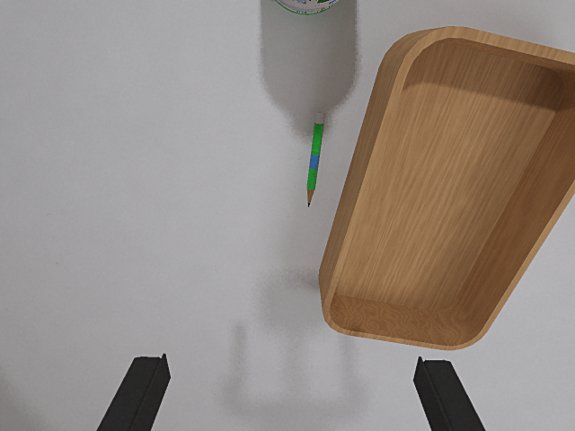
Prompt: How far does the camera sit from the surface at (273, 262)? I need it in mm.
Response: Approximately 357 mm

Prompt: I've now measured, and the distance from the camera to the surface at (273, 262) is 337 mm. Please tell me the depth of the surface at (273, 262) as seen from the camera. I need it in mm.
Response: 337 mm

